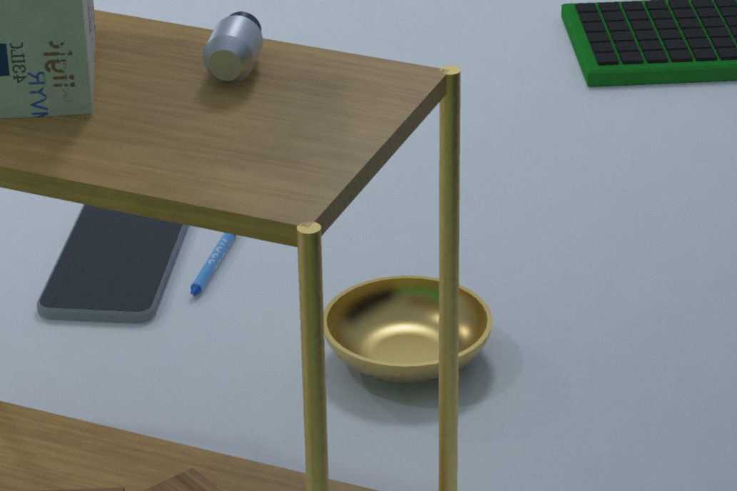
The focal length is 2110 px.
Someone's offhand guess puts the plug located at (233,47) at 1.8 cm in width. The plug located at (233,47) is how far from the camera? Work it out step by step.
Actual size: about 2.4 cm
Endpoints: (211, 35), (257, 58)
Size in the image = sqrt((257 - 211)^2 + (58 - 35)^2) = 51 px
Distance from the camera = focal length * actual size / size in the image = 2110 * 2.4 / 51 = 99.3 cm
